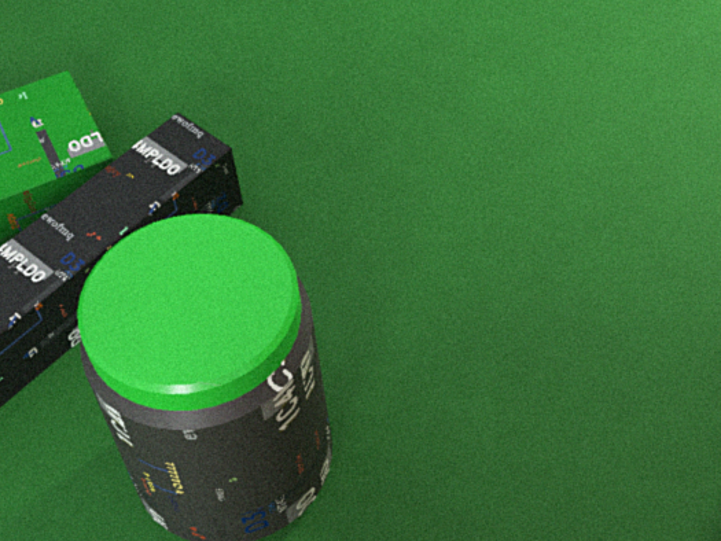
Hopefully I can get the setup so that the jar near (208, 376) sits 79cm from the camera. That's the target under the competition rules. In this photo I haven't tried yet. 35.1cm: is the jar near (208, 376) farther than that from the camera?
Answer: yes
